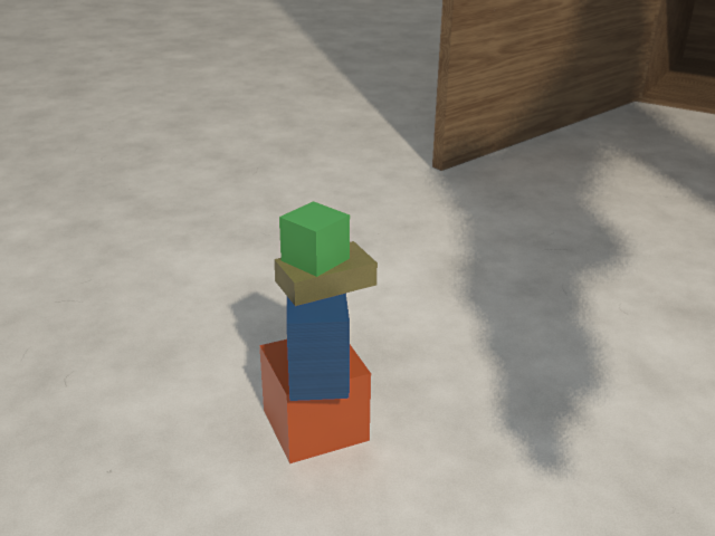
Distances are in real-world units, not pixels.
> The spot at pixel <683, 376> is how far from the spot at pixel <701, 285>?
133 mm
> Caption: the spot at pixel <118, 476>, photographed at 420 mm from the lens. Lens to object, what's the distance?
420 mm
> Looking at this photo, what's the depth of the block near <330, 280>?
394 mm
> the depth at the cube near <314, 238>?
379 mm
